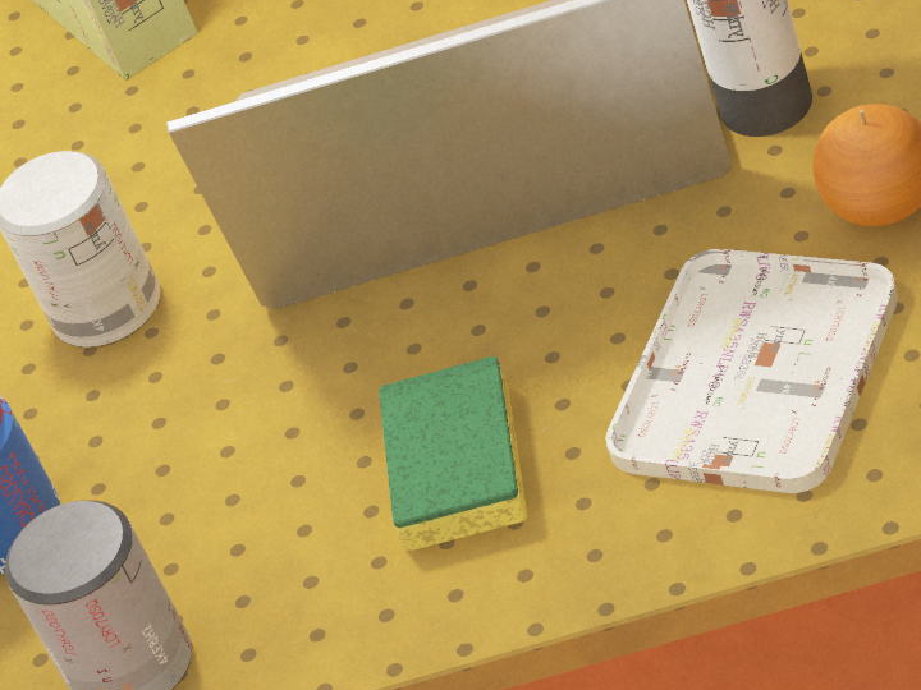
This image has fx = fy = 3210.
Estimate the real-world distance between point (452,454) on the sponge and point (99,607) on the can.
~23 cm
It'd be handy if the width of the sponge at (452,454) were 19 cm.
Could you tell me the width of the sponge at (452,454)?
~8 cm
